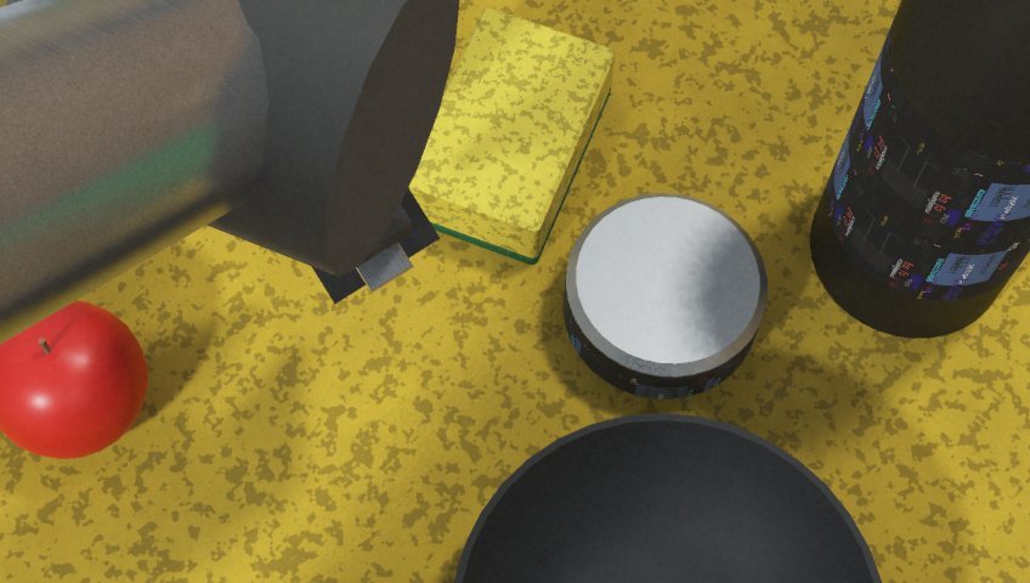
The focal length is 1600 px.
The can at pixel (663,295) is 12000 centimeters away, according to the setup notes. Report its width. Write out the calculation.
12000 centimeters can't be right, so I'll go by the picture.
Distance: about 66.5 cm
Endpoints: (566, 276), (761, 316)
Span in pixels = sqrt((761 - 566)^2 + (316 - 276)^2) = 199 px
True span = distance * span in pixels / focal length = 66.5 * 199 / 1600 = 8.3 cm
